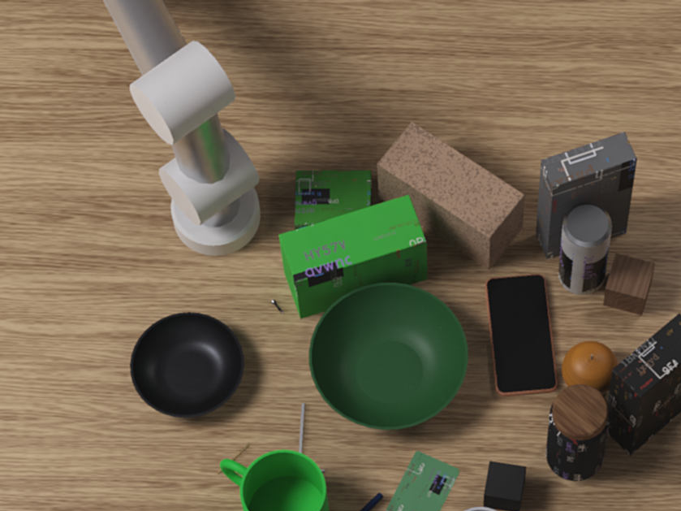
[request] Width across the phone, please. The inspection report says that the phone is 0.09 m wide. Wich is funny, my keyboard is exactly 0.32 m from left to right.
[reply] 0.09 m.
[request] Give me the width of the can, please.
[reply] 0.07 m.
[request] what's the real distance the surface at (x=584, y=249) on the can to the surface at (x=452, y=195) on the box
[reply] 0.23 m.
